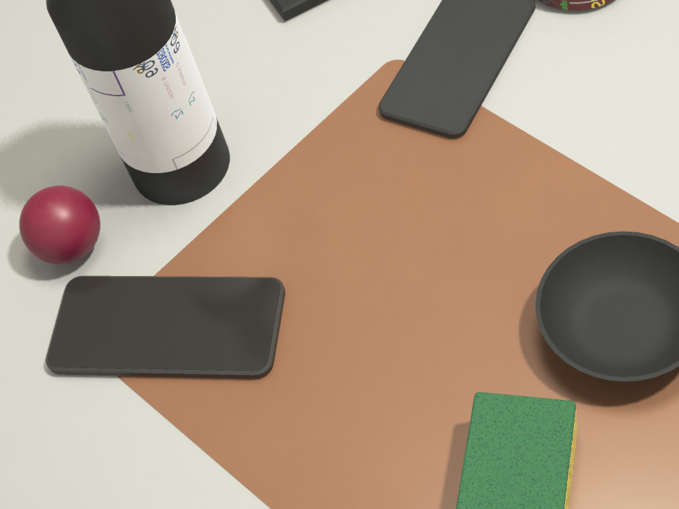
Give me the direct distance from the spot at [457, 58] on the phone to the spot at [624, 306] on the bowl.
0.252m
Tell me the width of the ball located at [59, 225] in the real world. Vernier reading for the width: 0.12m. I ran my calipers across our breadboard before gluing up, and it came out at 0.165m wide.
0.12m
